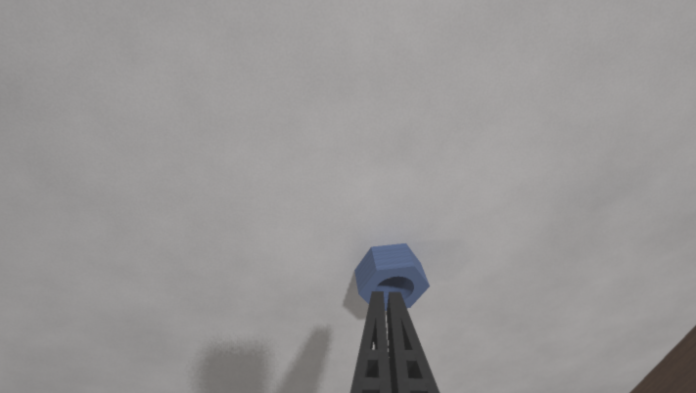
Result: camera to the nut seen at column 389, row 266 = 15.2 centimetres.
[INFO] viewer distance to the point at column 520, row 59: 12.1 centimetres
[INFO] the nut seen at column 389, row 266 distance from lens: 15.2 centimetres
